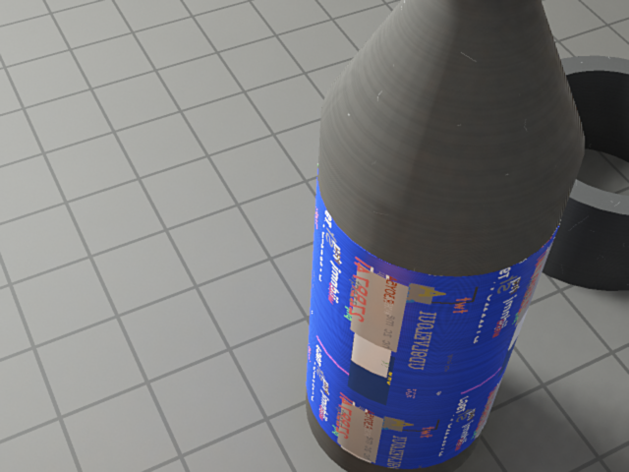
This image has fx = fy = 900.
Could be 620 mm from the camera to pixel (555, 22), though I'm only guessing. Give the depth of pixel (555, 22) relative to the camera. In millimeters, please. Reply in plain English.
The depth is 502 mm.
